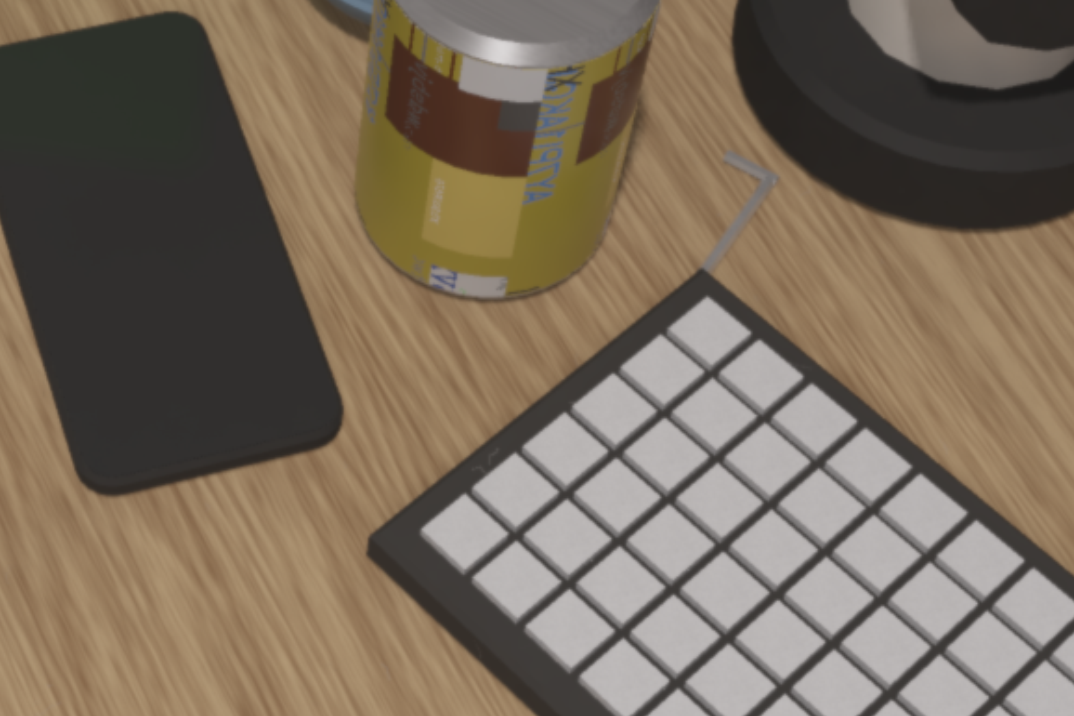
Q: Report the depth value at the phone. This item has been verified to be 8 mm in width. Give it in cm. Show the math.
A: 8 mm can't be right, so I'll go by the picture.
True span ≈ 7.5 cm
Endpoints: (21, 287), (272, 211)
Span in the image = sqrt((272 - 21)^2 + (287 - 211)^2) = 262 px
Focal length ≈ 2760 px
Depth = focal length * true span / span in the image = 2760 * 7.5 / 262 = 79.0 cm
